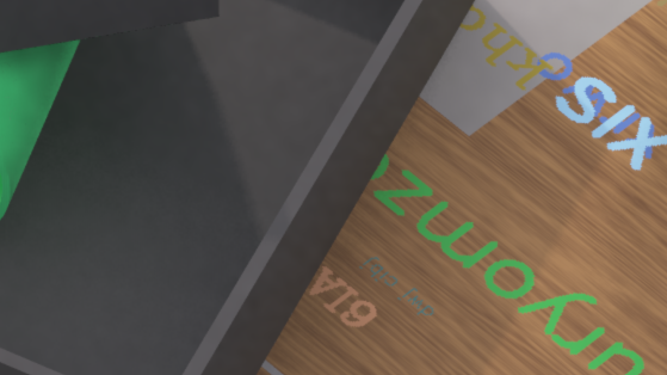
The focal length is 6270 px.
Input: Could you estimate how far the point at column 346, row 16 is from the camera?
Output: 2.31 m
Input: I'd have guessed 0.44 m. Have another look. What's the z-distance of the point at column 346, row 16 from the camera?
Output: 2.31 m
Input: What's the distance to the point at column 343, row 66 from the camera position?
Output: 2.29 m
